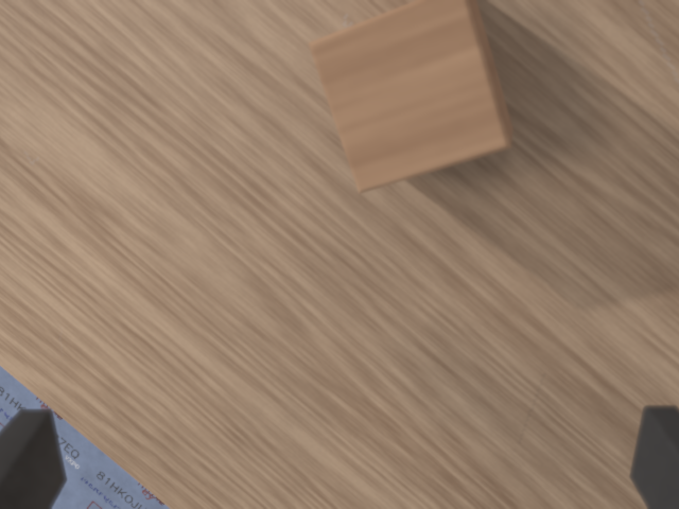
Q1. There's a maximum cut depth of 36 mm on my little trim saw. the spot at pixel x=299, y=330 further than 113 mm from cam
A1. yes

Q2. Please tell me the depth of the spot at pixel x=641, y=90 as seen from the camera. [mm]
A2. 119 mm

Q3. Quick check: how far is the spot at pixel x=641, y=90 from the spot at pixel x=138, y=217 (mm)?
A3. 107 mm

